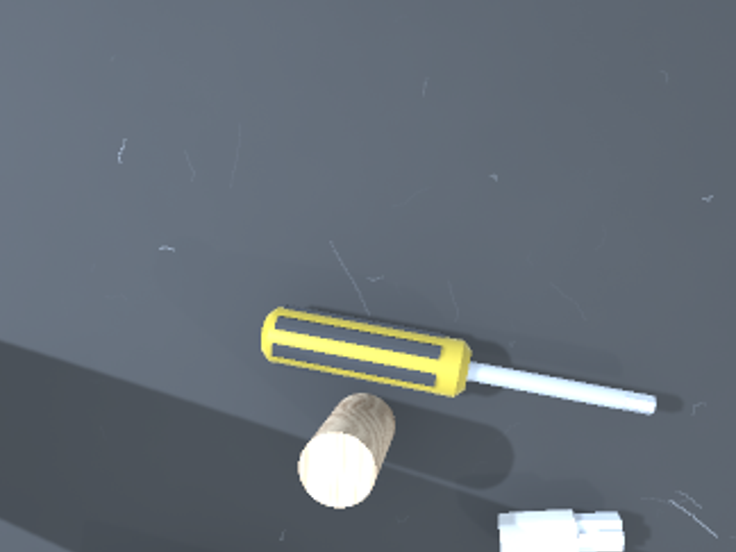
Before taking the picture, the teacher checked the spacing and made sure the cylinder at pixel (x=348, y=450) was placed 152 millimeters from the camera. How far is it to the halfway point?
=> 76 millimeters
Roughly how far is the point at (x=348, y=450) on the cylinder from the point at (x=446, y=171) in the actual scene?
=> 79 millimeters
